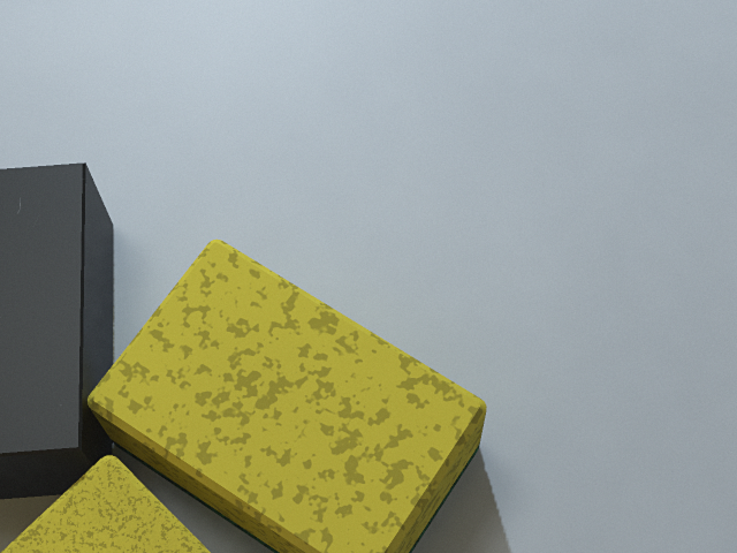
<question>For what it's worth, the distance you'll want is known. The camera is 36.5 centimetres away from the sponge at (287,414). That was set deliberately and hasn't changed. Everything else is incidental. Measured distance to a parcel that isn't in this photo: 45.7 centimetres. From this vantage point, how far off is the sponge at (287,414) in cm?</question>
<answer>36.5 centimetres</answer>
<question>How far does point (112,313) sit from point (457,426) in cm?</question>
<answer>approx. 12.3 centimetres</answer>
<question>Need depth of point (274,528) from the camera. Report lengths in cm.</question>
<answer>approx. 35.4 centimetres</answer>
